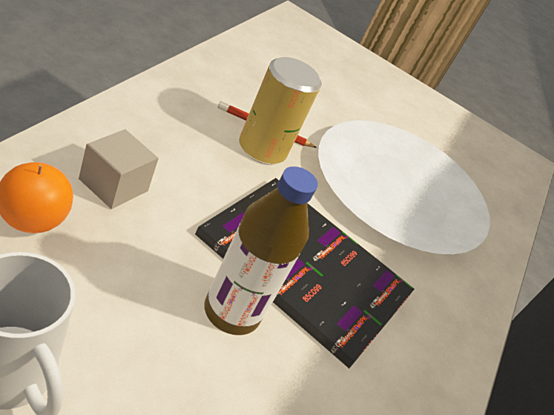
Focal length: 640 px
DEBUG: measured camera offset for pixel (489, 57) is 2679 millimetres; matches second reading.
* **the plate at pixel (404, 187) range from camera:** 769 millimetres
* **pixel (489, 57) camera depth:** 2679 millimetres
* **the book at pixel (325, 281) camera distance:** 599 millimetres
